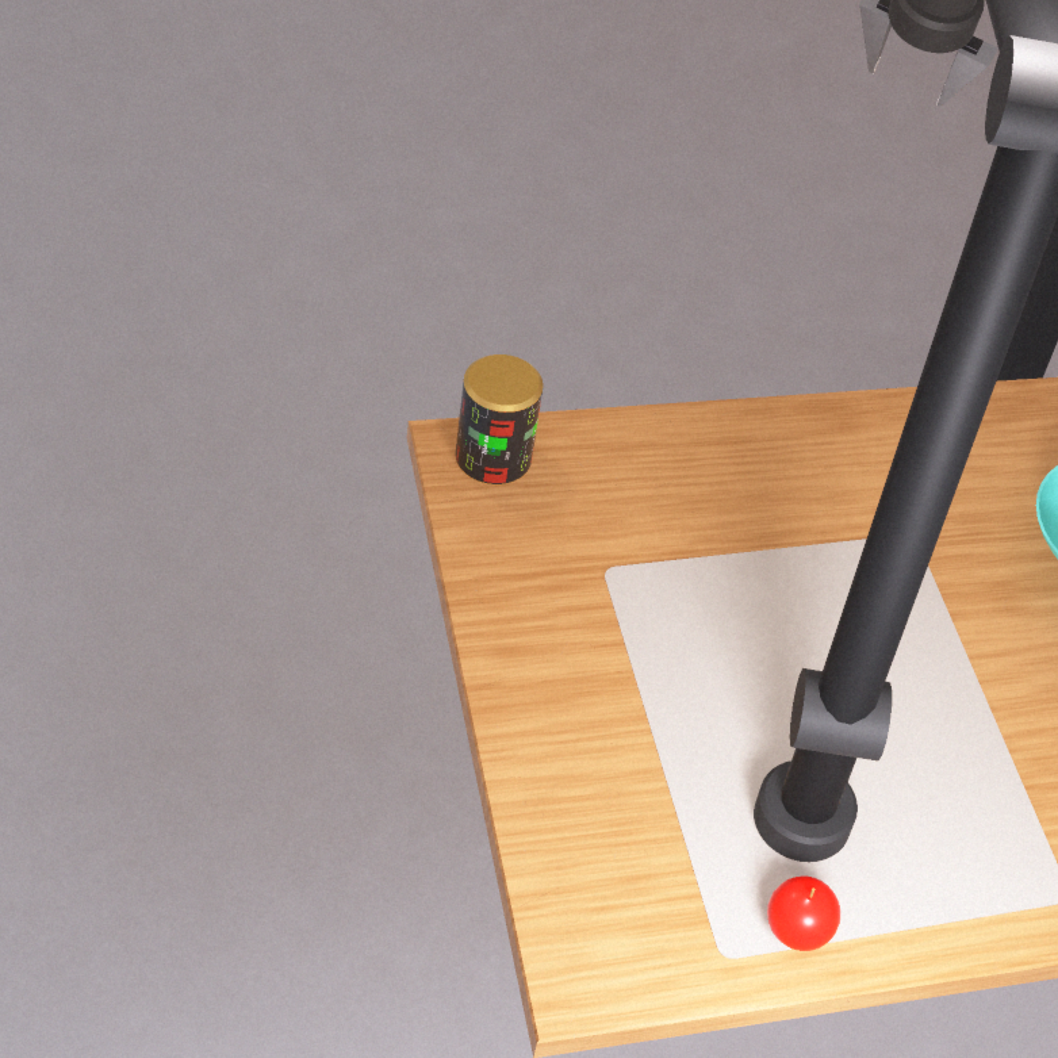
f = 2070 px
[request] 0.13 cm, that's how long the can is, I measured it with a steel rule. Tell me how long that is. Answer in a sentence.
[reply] About 0.13 meters, going by the photo. Is 0.13 cm a typo?
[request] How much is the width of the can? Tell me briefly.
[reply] Looks like 0.07 meters.
